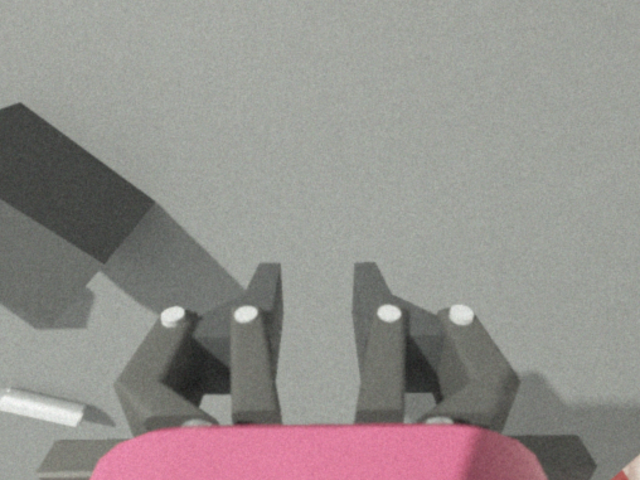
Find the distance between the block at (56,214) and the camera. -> 105 mm.
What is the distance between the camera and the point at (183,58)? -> 115 mm.
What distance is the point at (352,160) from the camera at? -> 131 mm.
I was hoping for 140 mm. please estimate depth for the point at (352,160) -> 131 mm.
